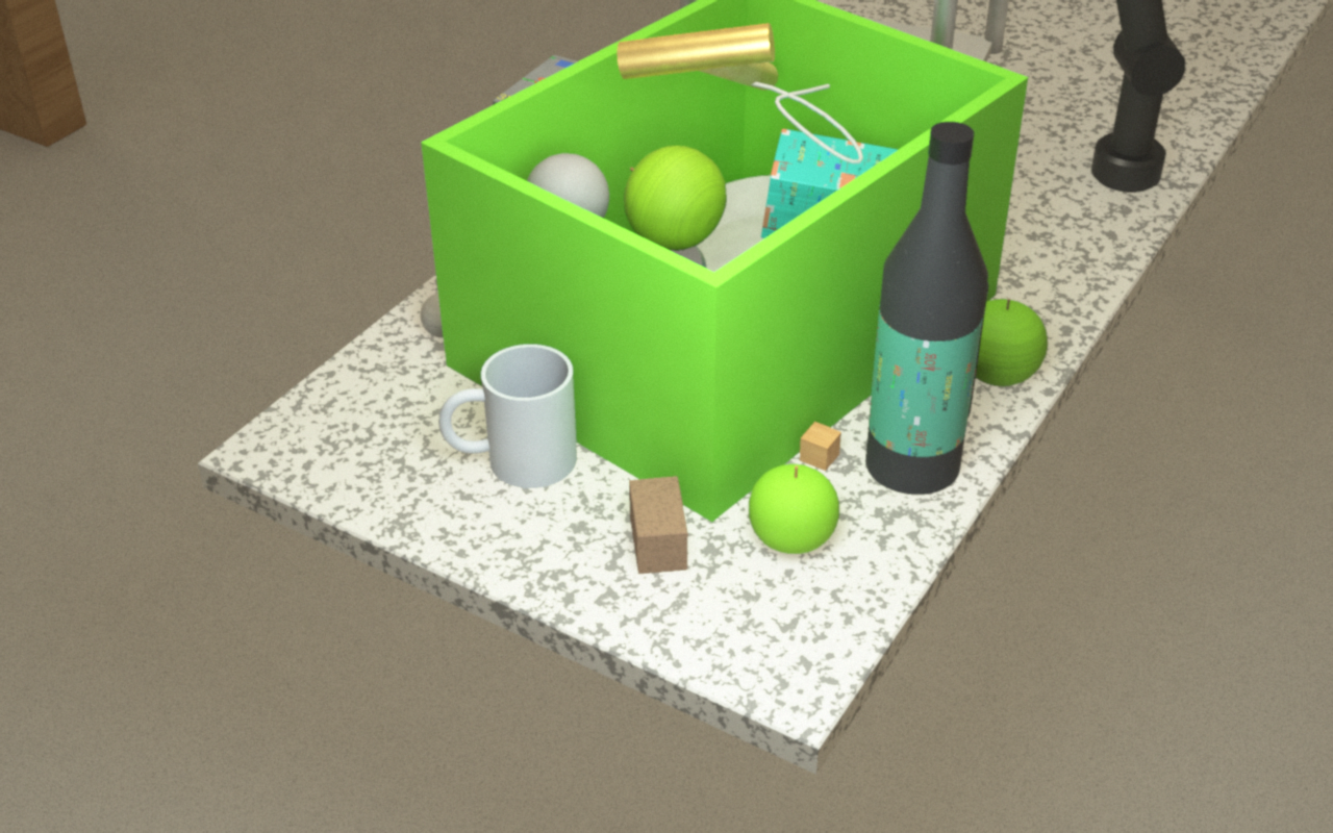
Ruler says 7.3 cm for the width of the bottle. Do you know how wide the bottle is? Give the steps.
Real size ≈ 7.3 cm (from the question)
No estimate is needed, so the answer is 7.3 cm.
